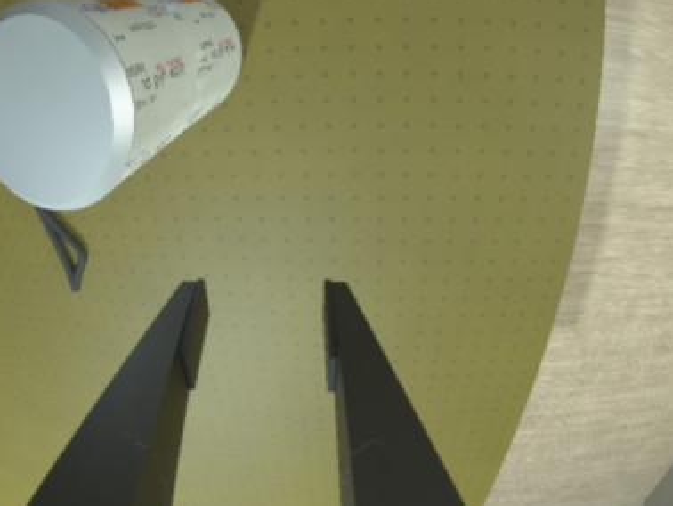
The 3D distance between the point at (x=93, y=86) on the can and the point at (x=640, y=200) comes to 108 cm.
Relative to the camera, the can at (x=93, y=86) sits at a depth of 10.4 cm.
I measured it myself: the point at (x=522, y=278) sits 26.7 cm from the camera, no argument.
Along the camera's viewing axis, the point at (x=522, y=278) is 26.7 cm out.
